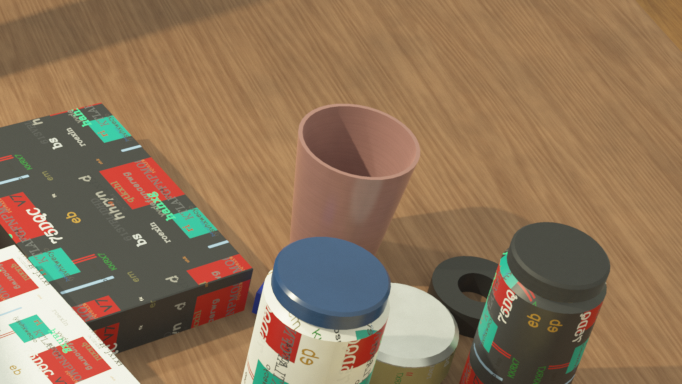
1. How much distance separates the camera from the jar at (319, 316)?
About 109.2 centimeters.
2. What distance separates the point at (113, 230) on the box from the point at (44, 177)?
About 7.2 centimeters.
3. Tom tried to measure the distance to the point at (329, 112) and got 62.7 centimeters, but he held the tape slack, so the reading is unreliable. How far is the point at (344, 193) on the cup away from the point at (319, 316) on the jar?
About 17.3 centimeters.
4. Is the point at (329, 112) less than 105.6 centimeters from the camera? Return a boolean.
False
